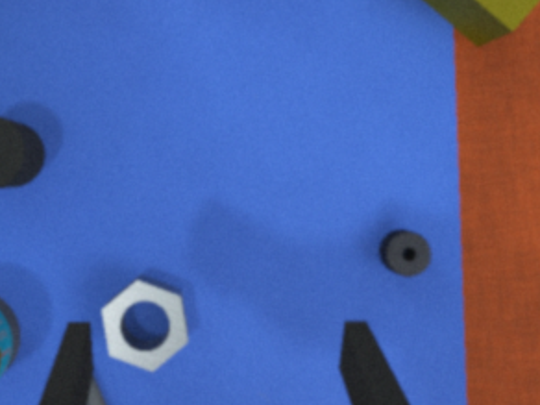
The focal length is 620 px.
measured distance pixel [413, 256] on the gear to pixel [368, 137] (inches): 2.5
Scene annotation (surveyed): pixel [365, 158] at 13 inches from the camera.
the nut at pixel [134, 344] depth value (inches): 12
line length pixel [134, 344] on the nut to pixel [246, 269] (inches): 2.7
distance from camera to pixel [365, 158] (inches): 13
